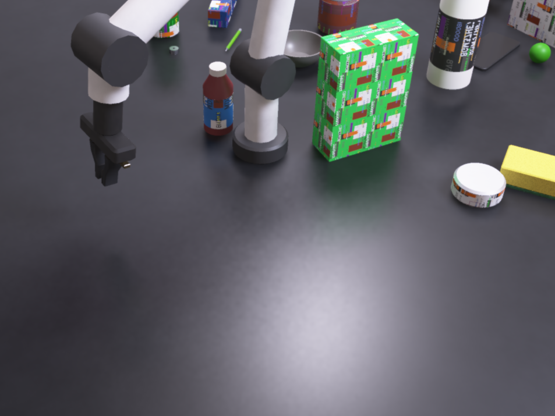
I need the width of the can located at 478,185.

0.08 meters.

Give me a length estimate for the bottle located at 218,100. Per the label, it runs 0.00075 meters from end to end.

That 0.00075 meters doesn't fit this picture. I'd estimate 0.14 meters.

